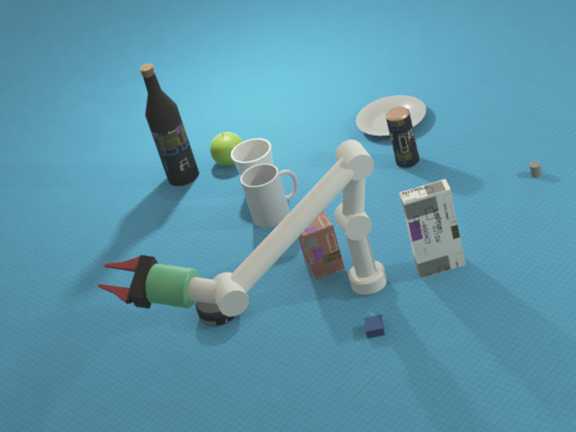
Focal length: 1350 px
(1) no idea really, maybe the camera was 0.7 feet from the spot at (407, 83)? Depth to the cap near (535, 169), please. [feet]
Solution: 9.2
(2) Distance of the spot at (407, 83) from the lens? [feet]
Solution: 10.6
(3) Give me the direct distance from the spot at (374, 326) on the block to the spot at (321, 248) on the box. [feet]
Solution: 0.7
